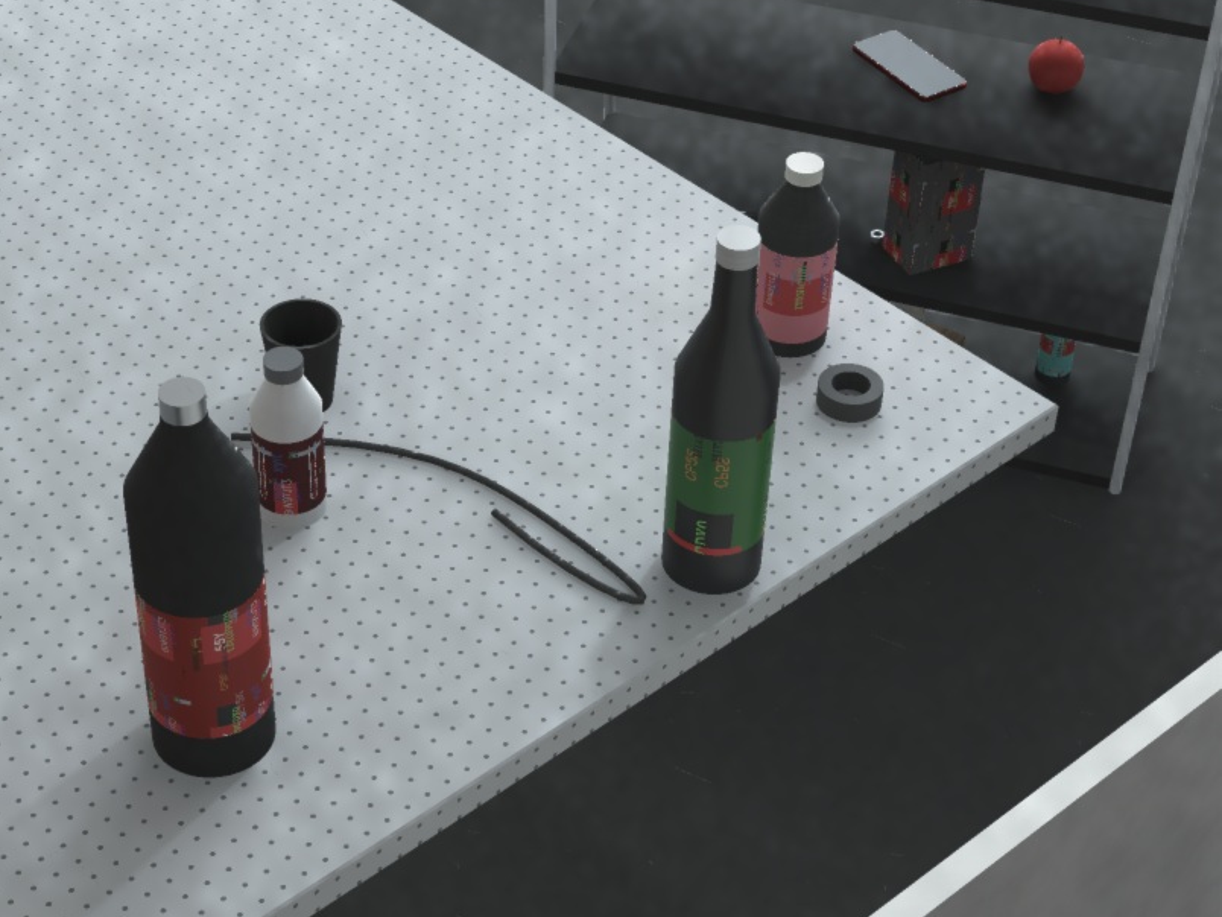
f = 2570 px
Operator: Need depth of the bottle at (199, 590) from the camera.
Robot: 1.68 meters
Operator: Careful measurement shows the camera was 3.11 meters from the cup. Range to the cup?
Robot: 3.11 meters
